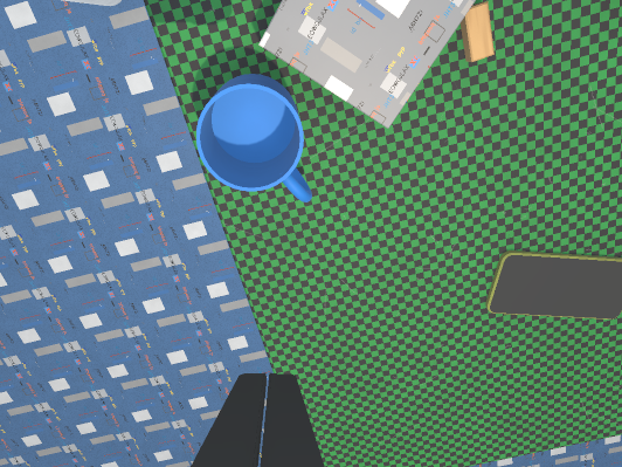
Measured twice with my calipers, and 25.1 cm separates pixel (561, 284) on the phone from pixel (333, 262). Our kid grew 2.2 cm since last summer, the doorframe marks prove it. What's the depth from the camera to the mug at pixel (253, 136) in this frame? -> 42.2 cm.
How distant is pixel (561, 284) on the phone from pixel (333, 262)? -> 25.1 cm.
